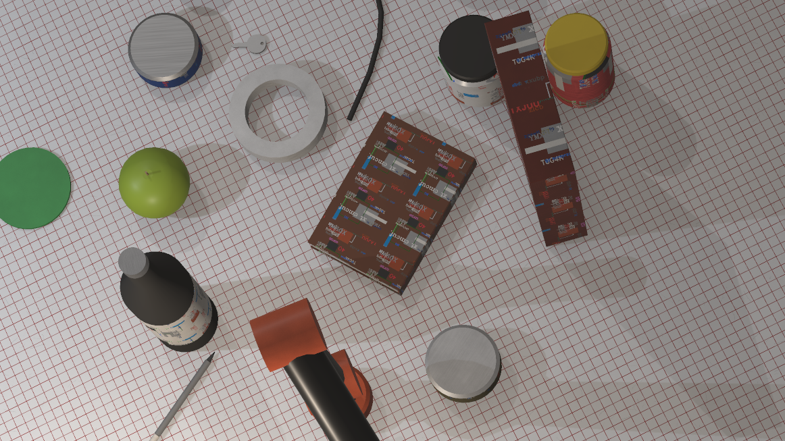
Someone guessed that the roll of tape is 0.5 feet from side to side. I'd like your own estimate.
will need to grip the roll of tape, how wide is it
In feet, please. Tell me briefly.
Measured across, the roll of tape comes to 0.4 feet.

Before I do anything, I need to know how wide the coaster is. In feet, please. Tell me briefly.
Edge to edge, the coaster spans 0.3 feet.

